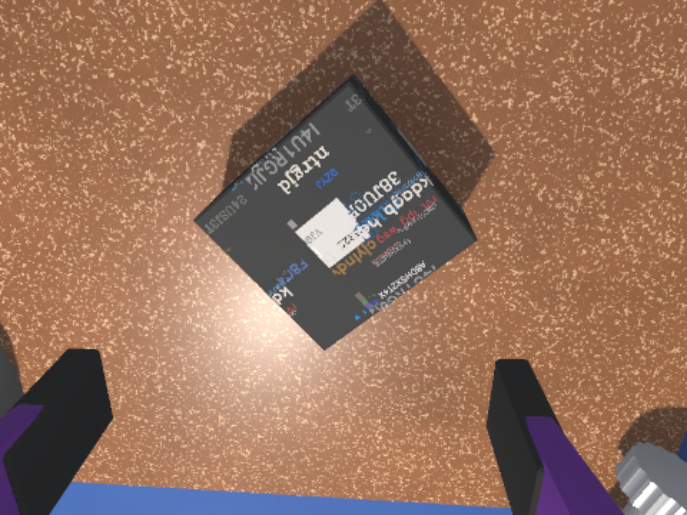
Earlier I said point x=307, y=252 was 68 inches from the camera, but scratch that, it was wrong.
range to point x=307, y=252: 6 inches.
